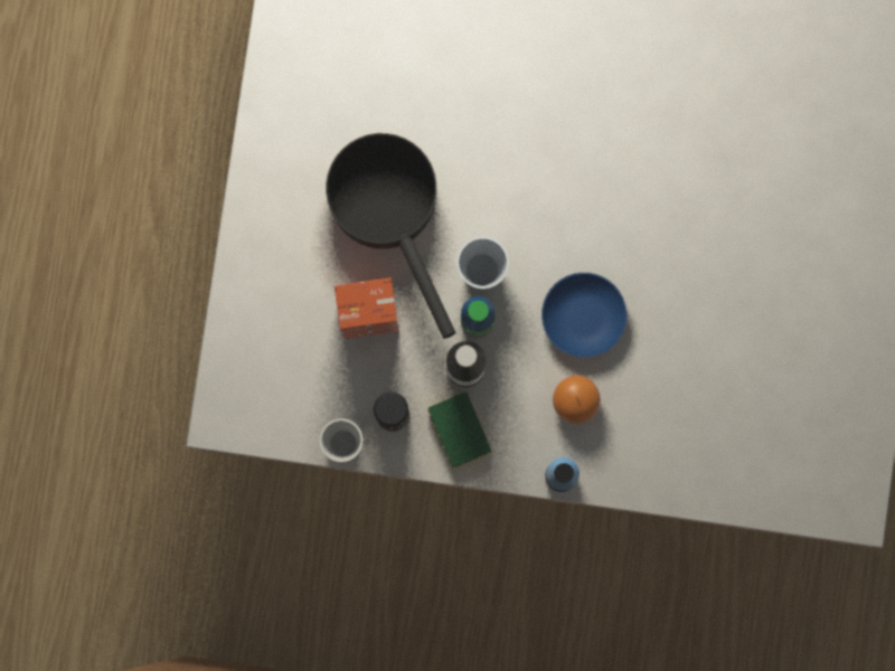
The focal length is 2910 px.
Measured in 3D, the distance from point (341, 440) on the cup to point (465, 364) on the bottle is 0.31 m.
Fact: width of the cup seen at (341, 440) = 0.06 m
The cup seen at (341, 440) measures 0.06 m across.
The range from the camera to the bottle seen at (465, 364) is 4.04 m.
